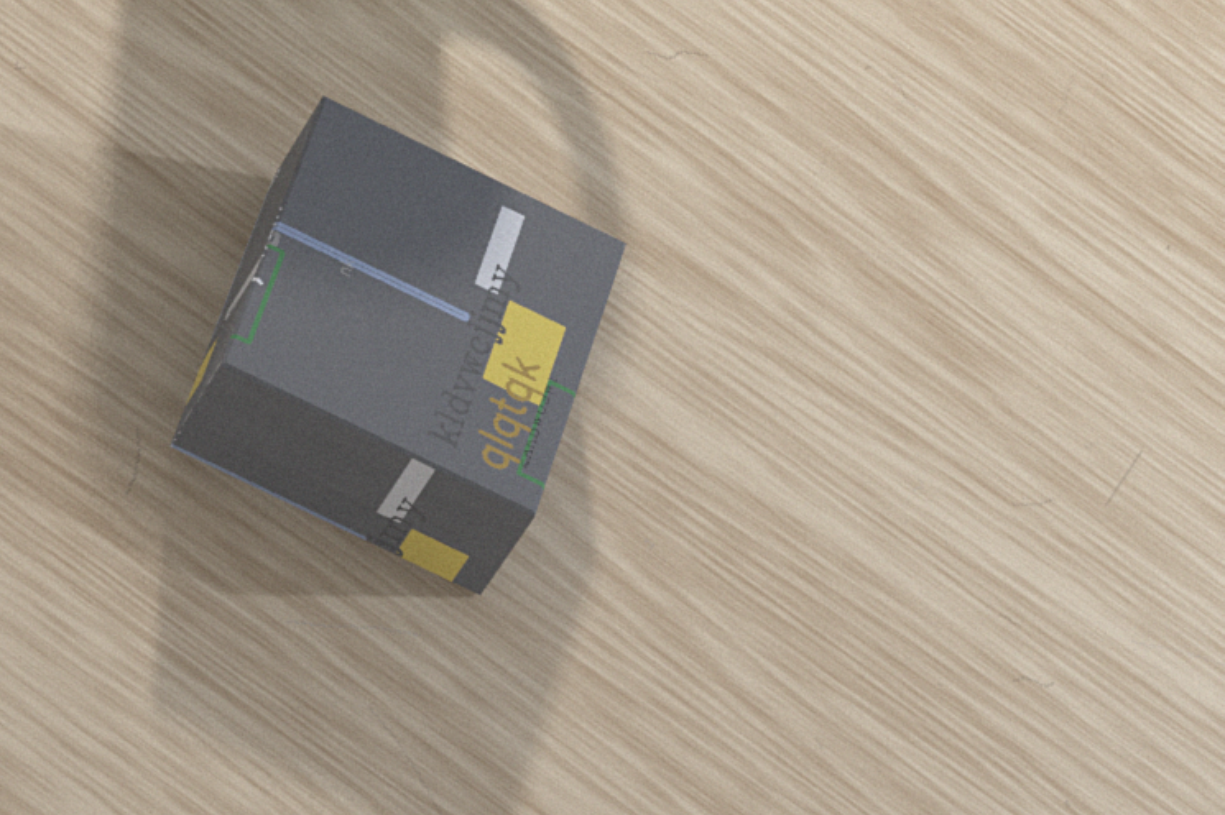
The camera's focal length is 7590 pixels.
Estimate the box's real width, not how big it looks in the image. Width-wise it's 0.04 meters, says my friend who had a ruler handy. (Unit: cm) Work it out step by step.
Physical size = 4.0 cm, as given
So the width is 4.0 cm.
